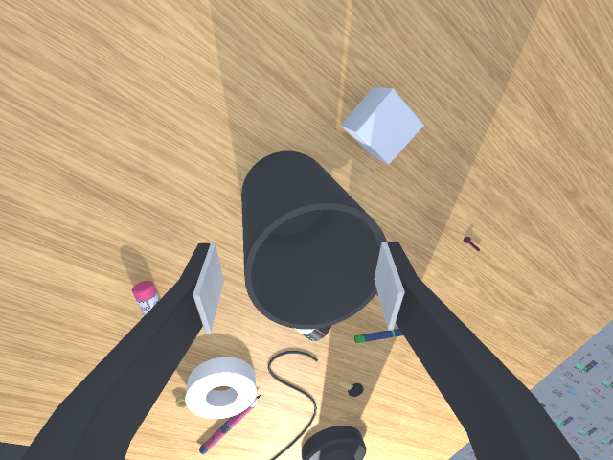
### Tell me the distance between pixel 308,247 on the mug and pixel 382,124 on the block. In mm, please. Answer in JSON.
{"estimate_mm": 106}

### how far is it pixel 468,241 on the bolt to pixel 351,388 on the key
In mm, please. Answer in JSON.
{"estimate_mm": 227}

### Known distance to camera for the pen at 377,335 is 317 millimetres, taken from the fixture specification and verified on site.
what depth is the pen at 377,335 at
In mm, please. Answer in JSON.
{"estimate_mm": 317}

